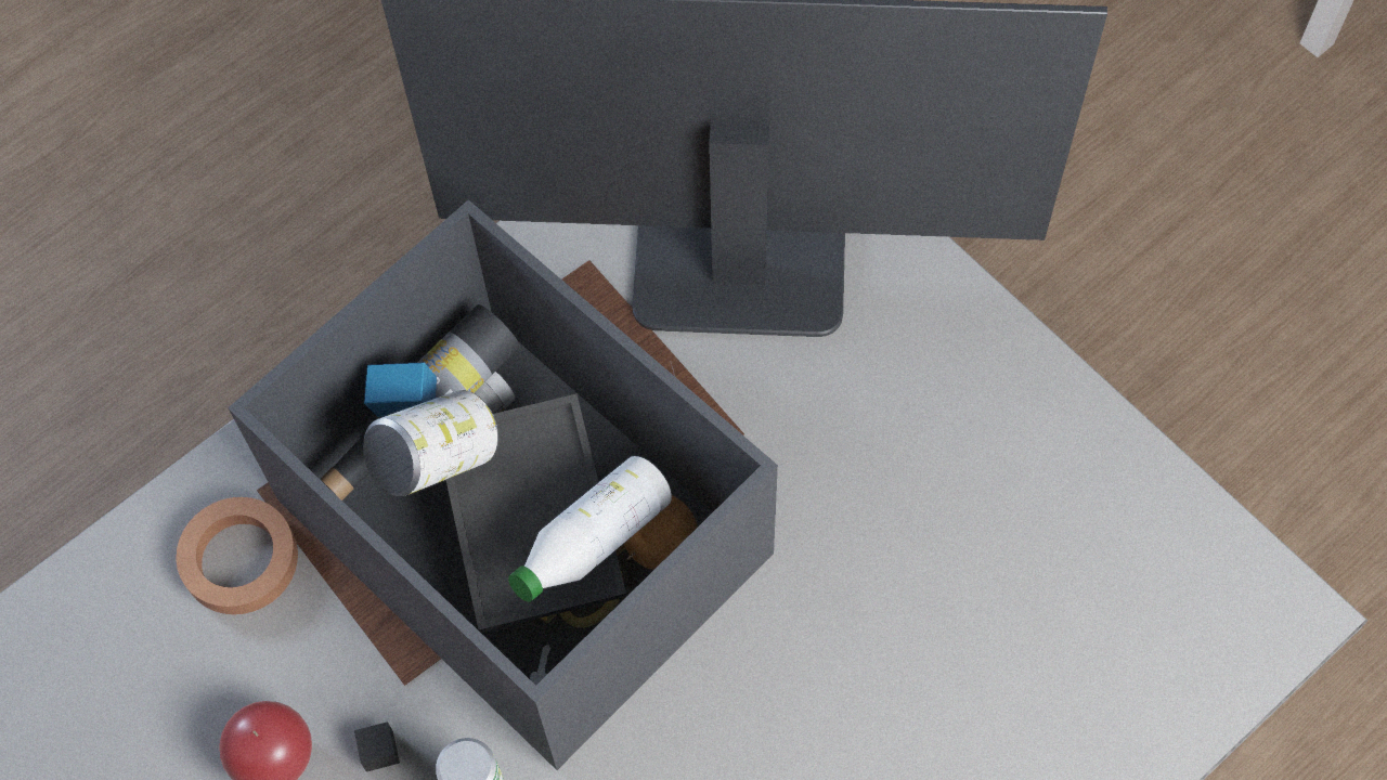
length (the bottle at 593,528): 0.18 metres
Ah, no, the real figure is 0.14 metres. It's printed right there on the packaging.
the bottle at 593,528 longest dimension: 0.14 metres
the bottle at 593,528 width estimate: 0.04 metres
